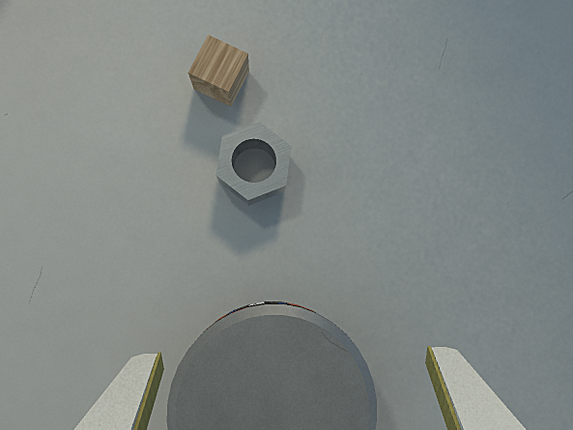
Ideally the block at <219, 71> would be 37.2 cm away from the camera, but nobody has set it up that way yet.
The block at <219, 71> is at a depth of 23.4 cm.
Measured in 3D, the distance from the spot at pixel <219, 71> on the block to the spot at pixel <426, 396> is 18 cm.
